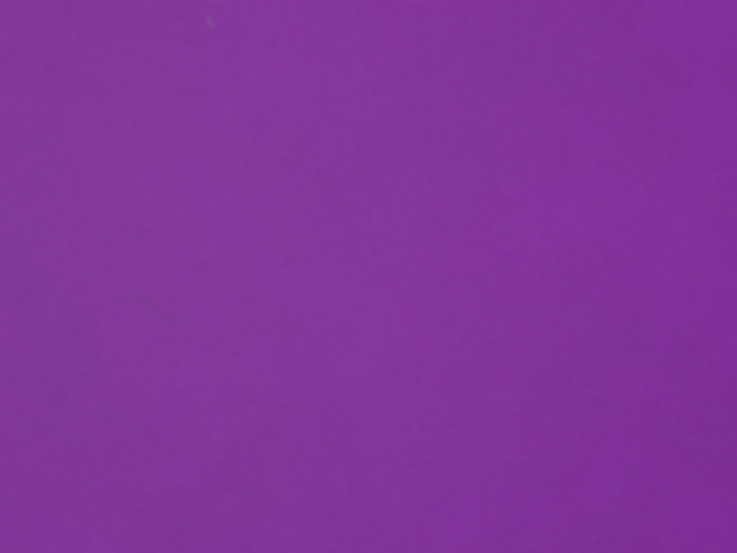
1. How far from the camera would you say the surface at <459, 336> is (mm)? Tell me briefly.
Relative to the camera, the surface at <459, 336> sits at a depth of 141 millimetres.
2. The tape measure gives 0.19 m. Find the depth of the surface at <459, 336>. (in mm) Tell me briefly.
Along the camera's viewing axis, the surface at <459, 336> is 190 millimetres out.
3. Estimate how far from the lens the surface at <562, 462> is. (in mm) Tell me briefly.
The surface at <562, 462> has a depth from the camera of 186 millimetres.
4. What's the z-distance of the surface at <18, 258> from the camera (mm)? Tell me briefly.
Along the camera's viewing axis, the surface at <18, 258> is 194 millimetres out.
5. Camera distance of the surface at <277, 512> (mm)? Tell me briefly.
The distance from the camera to the surface at <277, 512> is 186 millimetres.
